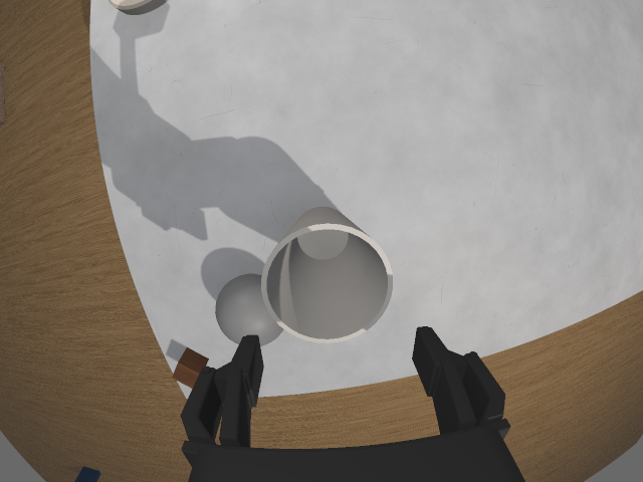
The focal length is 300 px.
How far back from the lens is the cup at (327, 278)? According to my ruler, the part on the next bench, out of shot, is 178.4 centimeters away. 24.2 centimeters
